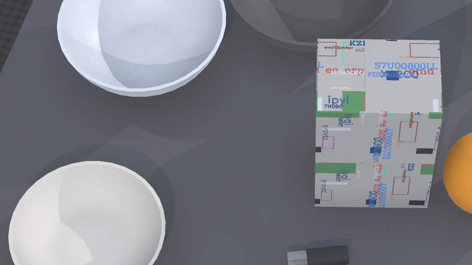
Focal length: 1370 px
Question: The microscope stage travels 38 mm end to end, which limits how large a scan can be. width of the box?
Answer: 91 mm

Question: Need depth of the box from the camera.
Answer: 1002 mm

